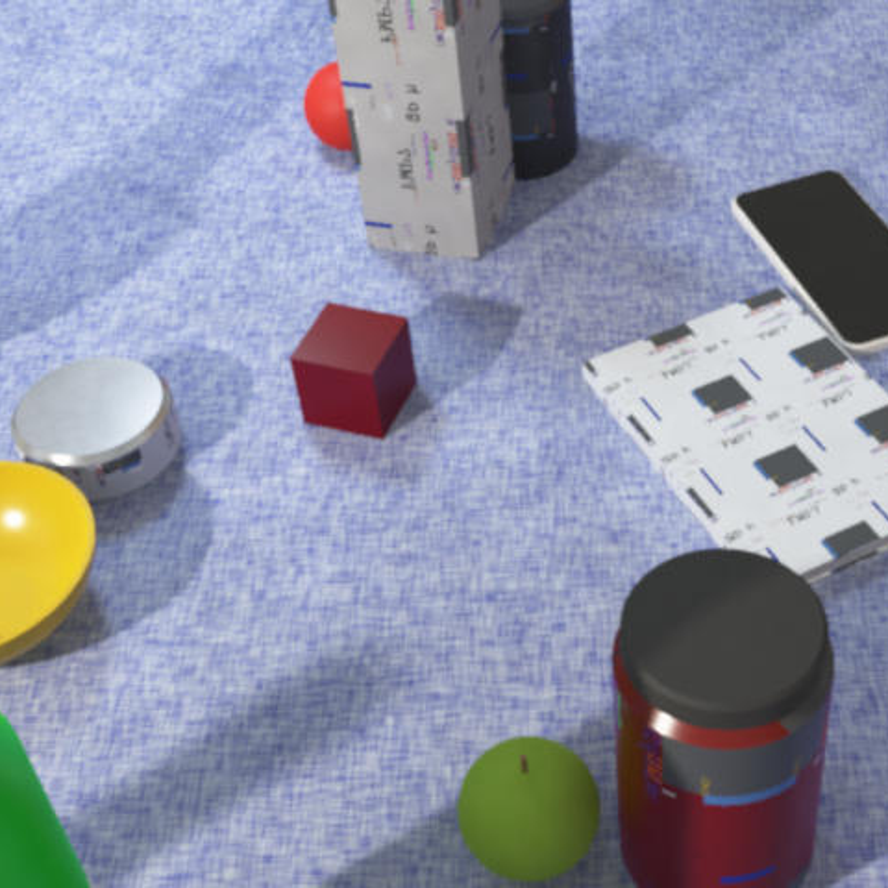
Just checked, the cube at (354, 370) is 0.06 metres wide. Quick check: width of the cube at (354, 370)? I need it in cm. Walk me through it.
Real size ≈ 6.0 cm (your figure)
There's nothing to calculate: the width is 6.0 cm.
